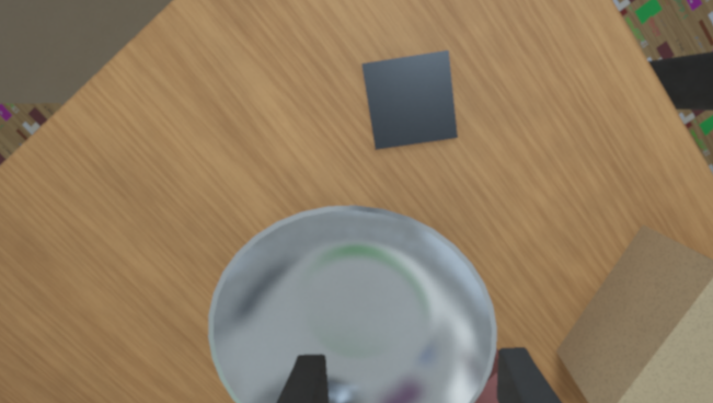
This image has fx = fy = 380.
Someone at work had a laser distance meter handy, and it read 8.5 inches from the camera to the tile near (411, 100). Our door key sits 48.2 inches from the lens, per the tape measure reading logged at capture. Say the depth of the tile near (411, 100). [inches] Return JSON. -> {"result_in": 8.5}
